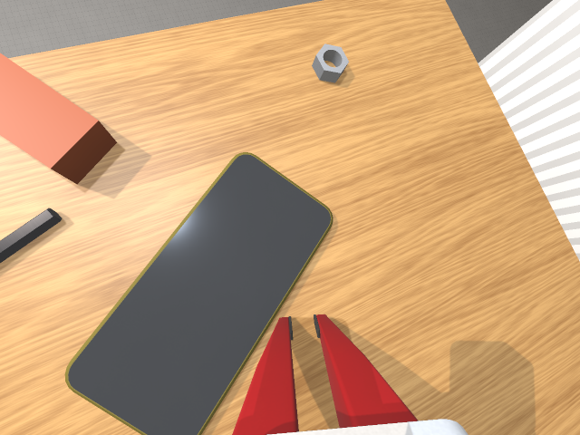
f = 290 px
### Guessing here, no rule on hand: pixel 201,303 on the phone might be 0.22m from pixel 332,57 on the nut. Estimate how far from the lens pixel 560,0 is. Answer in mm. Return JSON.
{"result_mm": 373}

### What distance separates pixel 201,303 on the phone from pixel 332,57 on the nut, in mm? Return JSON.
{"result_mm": 173}

